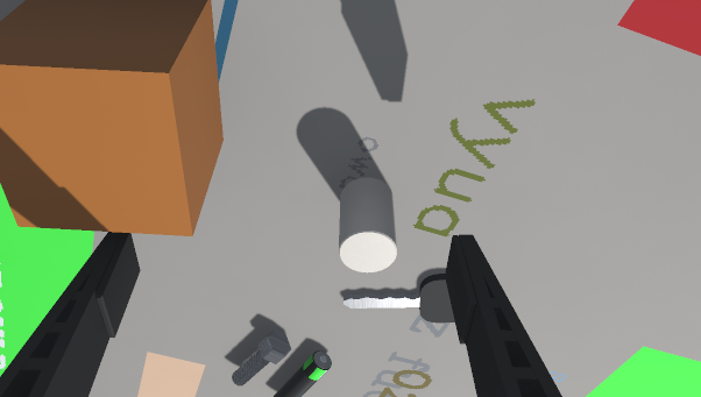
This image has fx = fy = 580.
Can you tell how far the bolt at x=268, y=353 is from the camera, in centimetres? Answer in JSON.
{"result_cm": 26}

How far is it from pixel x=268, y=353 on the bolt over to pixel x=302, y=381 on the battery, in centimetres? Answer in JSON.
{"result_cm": 2.9}

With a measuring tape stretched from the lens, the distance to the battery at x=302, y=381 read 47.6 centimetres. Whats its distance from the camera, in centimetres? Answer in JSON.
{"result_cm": 47.6}

